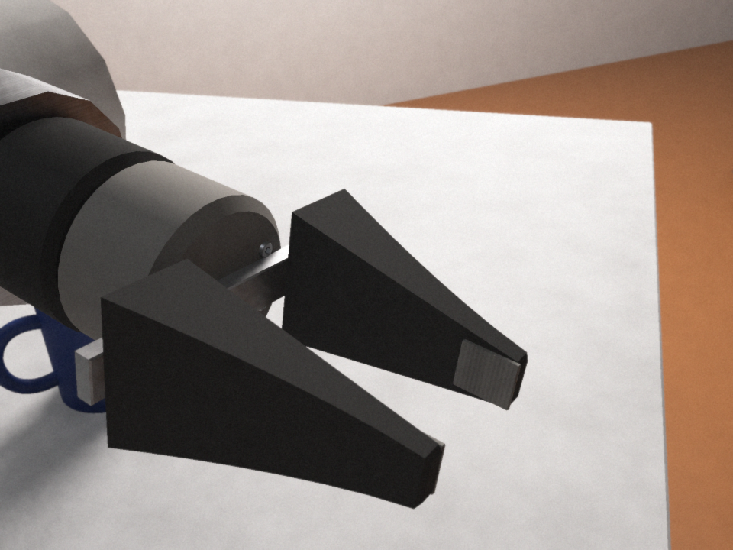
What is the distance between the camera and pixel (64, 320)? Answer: 24 cm
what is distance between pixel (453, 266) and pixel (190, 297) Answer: 49.8 cm
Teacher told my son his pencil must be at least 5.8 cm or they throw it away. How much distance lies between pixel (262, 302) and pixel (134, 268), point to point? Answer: 4.4 cm
